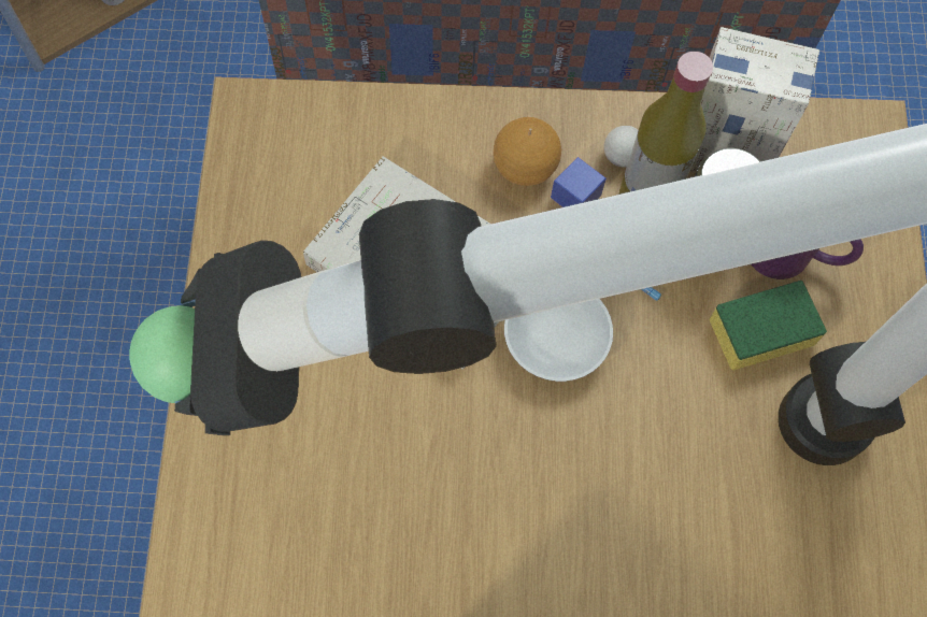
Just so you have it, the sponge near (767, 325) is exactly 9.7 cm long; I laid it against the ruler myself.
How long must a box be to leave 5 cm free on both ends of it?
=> 19.7 cm
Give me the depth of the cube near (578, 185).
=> 112.8 cm
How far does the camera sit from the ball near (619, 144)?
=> 114.3 cm
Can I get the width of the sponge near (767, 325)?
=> 6.5 cm
